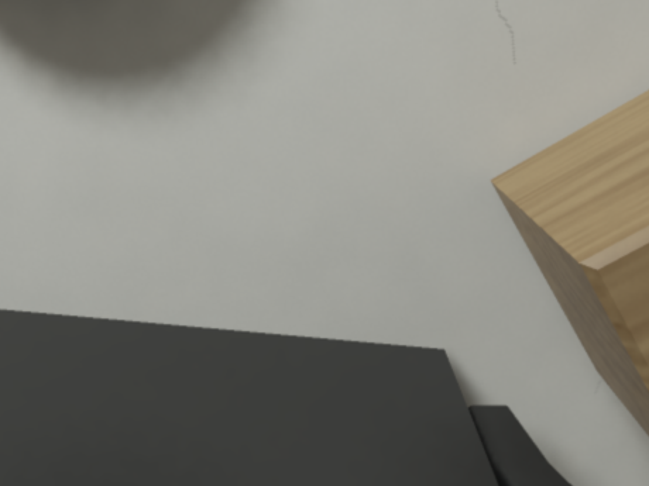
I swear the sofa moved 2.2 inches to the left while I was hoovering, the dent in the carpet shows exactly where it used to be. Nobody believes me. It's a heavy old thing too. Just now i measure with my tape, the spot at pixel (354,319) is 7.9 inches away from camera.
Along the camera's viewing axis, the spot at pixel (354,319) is 7.9 inches out.
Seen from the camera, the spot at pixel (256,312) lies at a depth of 7.9 inches.
